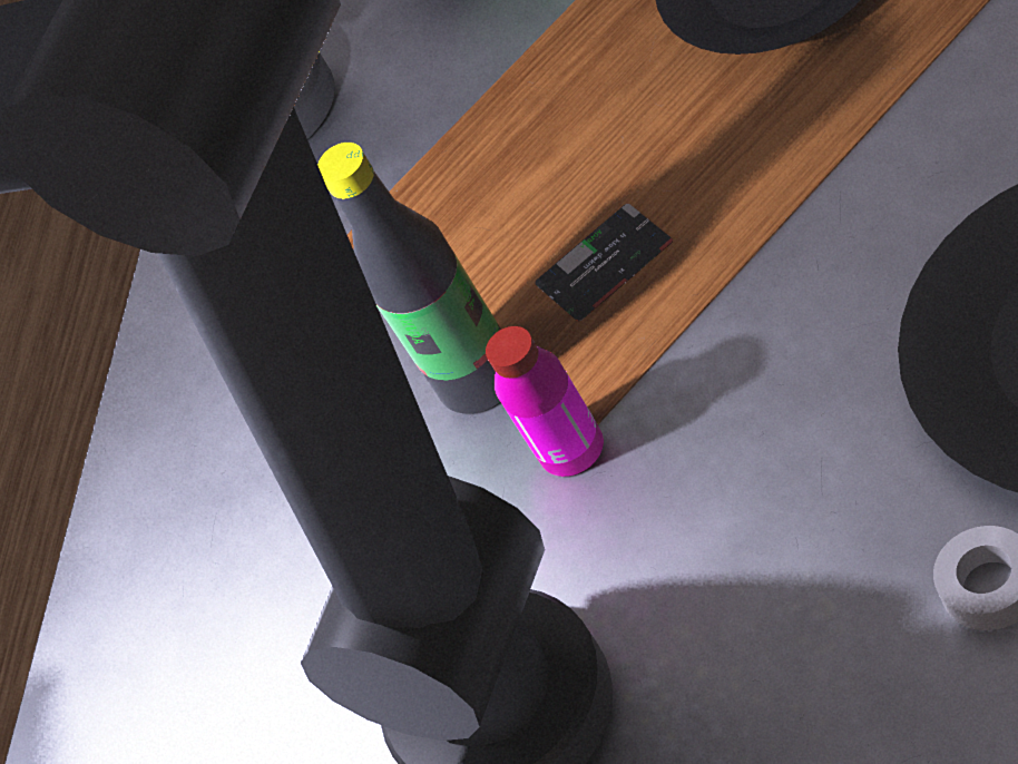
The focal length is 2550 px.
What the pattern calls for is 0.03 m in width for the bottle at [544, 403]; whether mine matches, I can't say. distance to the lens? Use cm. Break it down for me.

Physical size ~ 4.4 cm
Opposite edges: (512, 418), (572, 381)
Apparent size = sqrt((572 - 512)**2 + (418 - 381)**2) = 70 px
Distance = focal length * physical size / apparent size = 2550 * 4.4 / 70 = 160.3 cm
